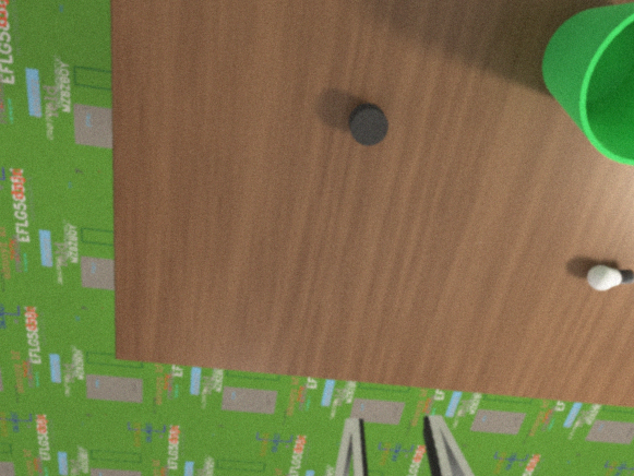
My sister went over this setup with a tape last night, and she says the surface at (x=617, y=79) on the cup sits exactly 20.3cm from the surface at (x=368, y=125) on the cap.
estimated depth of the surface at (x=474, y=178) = 47.4cm
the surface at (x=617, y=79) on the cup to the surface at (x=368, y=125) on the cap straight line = 20.3cm
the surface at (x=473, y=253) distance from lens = 51cm
